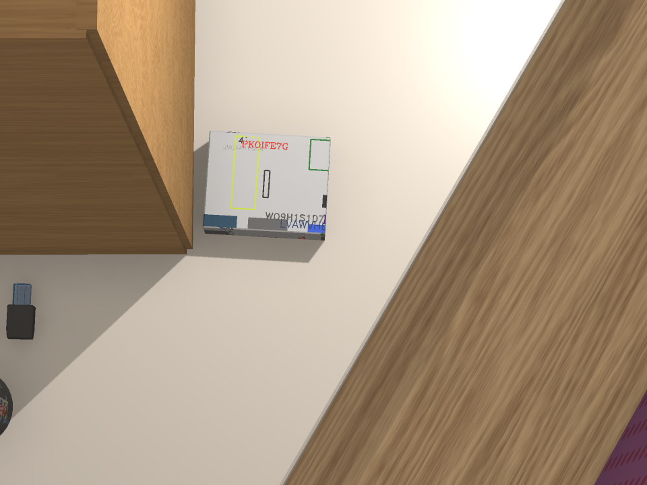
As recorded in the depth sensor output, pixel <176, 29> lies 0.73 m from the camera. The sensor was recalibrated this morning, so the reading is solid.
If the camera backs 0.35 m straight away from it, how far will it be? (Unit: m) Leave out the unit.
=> 1.08
